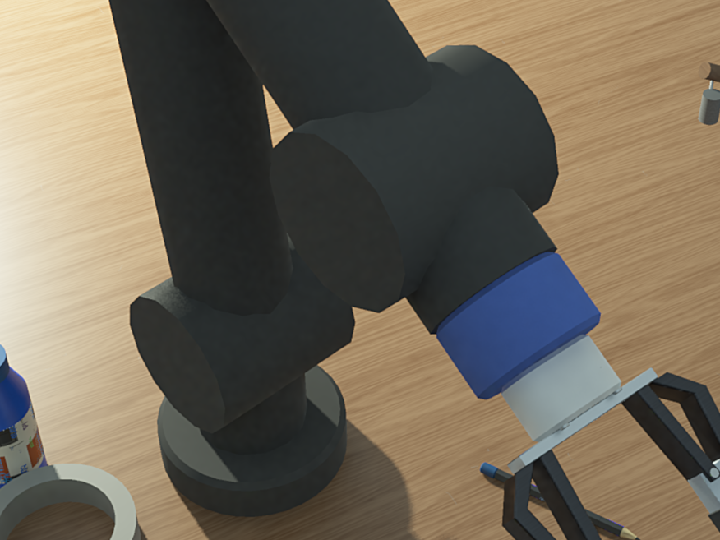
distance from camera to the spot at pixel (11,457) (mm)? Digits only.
933
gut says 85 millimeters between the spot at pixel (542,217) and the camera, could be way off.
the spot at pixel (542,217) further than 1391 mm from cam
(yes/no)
no
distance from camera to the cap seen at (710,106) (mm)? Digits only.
977
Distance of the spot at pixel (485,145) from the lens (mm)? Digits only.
673
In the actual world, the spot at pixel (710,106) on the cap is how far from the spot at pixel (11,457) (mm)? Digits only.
524
